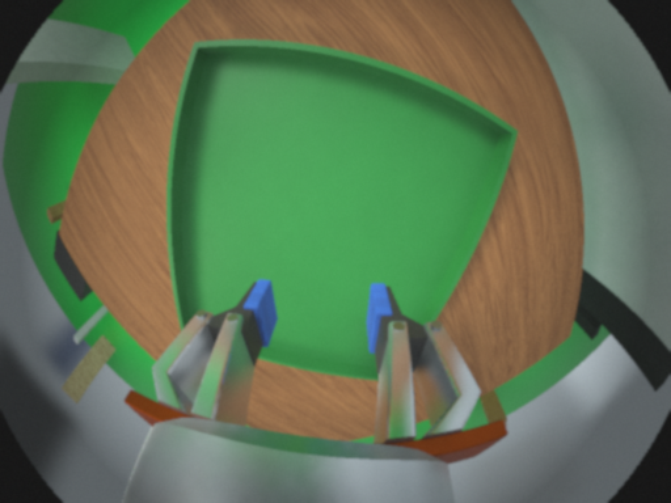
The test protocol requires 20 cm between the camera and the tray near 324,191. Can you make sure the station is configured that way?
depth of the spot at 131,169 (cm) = 17
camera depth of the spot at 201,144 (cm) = 16
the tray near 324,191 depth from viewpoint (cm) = 18
